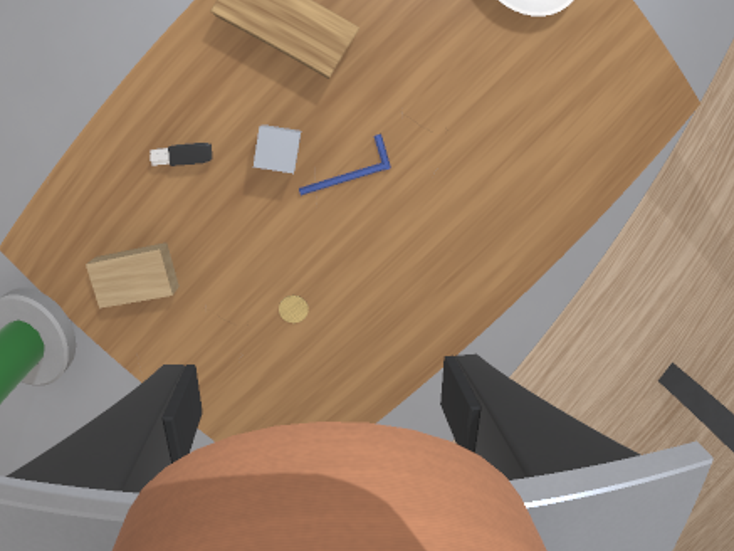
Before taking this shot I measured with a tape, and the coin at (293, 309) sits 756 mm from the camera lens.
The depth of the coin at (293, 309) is 756 mm.
